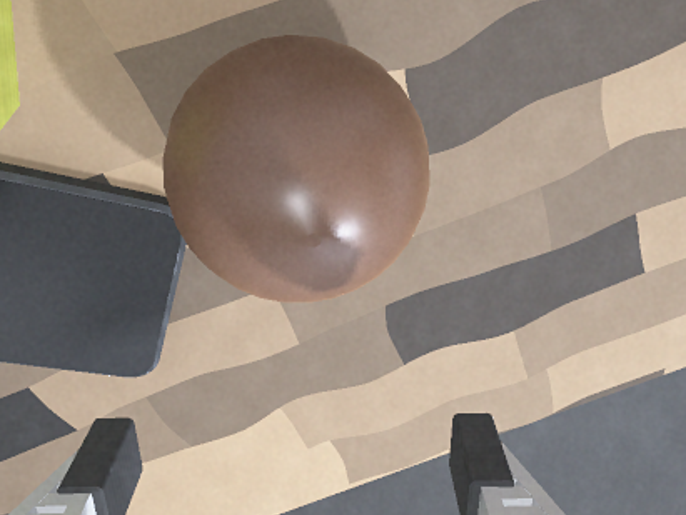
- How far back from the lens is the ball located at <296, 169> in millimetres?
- Approximately 130 millimeters.
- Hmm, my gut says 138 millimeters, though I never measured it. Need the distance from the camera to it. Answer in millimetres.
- Approximately 130 millimeters.
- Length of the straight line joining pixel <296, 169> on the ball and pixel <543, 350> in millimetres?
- Approximately 169 millimeters.
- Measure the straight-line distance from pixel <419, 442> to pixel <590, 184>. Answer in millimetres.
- Approximately 134 millimeters.
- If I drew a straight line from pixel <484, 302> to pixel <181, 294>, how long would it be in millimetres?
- Approximately 112 millimeters.
